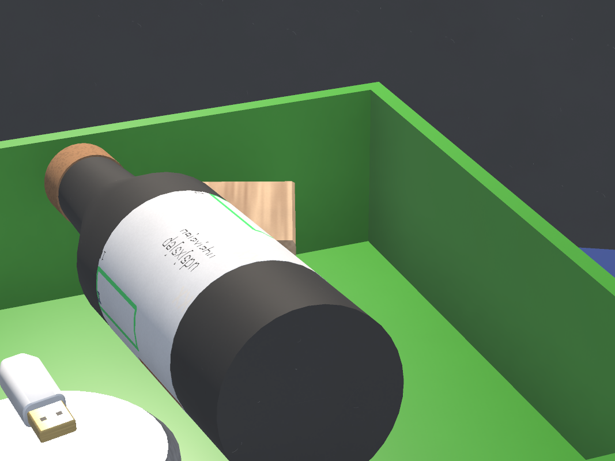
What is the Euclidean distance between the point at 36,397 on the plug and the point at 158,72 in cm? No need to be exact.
49
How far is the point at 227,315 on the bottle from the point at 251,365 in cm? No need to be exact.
2
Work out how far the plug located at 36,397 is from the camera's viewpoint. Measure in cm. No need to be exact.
65
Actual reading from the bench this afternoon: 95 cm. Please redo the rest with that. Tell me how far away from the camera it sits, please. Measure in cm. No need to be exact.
95
